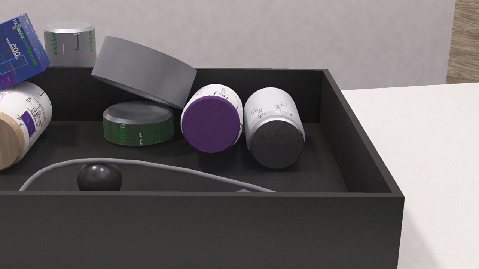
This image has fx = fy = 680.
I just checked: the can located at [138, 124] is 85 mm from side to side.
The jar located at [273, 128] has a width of 63 mm.
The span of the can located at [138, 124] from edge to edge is 85 mm.
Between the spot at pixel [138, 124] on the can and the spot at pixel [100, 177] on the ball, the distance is 166 mm.
